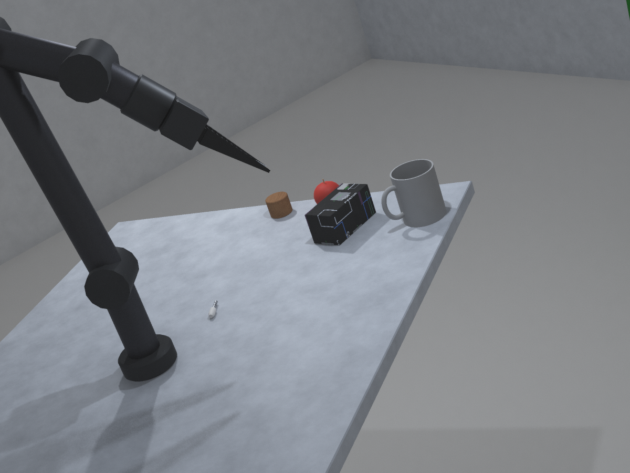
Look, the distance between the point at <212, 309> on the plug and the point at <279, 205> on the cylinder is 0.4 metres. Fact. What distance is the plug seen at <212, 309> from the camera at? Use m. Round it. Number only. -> 2.2
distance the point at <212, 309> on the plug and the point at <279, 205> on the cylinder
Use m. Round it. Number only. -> 0.4
